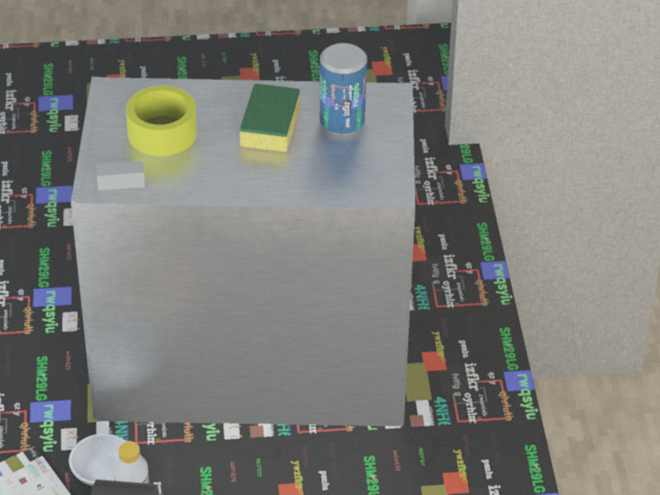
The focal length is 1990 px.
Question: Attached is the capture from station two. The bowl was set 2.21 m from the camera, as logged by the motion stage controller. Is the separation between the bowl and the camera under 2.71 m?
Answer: yep

